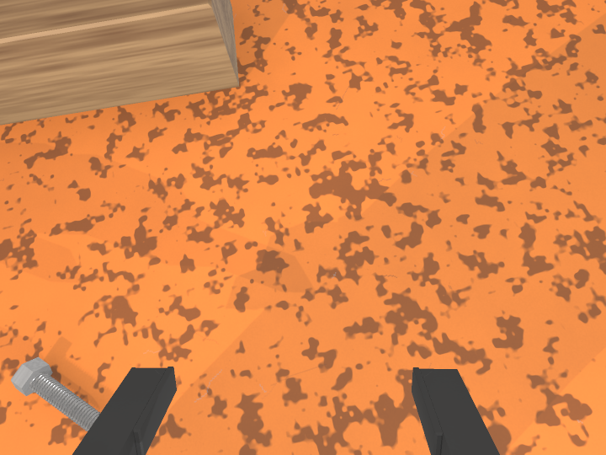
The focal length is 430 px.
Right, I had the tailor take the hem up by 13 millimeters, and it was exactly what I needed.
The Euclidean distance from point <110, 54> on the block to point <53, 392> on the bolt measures 148 millimeters.
